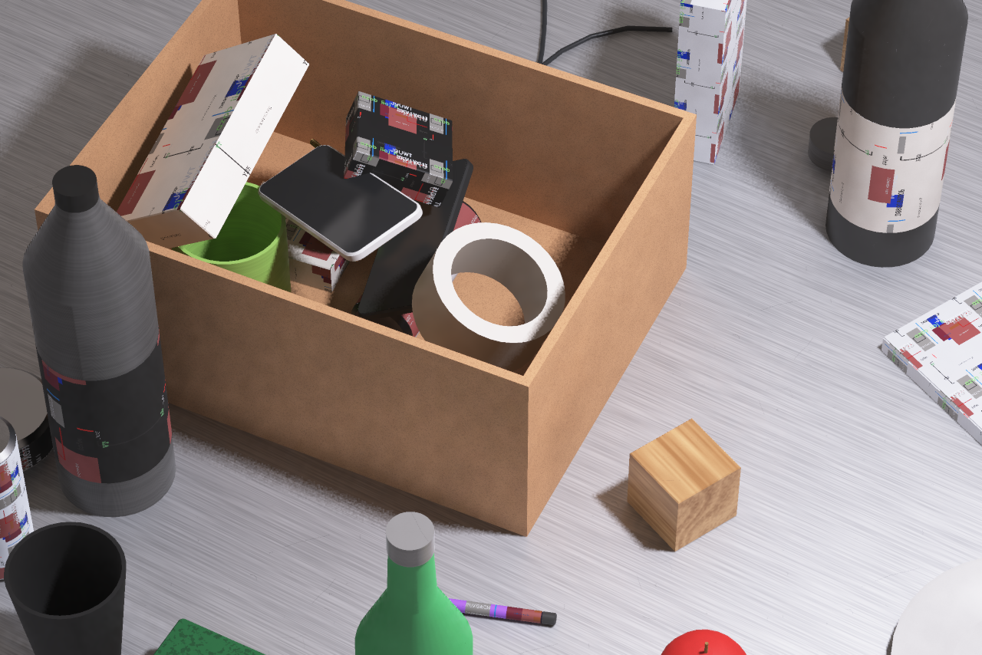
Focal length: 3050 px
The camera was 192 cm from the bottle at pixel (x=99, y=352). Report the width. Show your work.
Distance from the camera: about 192.0 cm (given)
Edges: (36, 348), (159, 333)
Size in the image = sqrt((159 - 36)^2 + (348 - 333)^2) = 124 px
Actual size = distance from the camera * size in the image / focal length = 192.0 * 124 / 3050 = 7.8 cm
